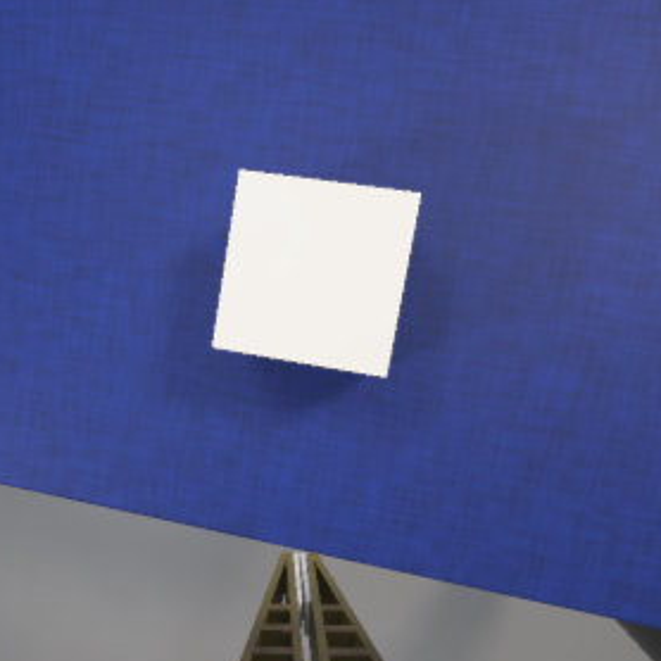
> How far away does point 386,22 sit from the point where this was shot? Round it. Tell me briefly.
It's roughly 26 cm from the lens.
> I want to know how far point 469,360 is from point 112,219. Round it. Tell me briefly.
Just about 16 cm.
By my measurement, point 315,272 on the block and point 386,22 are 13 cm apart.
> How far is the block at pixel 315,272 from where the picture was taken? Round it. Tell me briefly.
The camera is 21 cm from the block at pixel 315,272.
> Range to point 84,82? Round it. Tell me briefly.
It's 28 cm away.
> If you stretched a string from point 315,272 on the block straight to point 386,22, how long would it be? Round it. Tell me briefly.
The answer is 13 cm.
